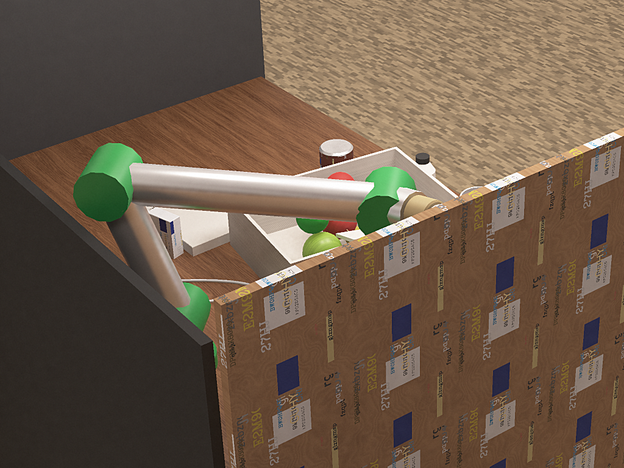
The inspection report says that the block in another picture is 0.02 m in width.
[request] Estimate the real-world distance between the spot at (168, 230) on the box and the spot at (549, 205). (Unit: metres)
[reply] Straight line: 0.9 m.
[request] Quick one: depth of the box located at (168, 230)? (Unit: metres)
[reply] Close to 2.79 m.
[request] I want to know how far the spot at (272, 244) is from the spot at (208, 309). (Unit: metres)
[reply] Straight line: 0.23 m.
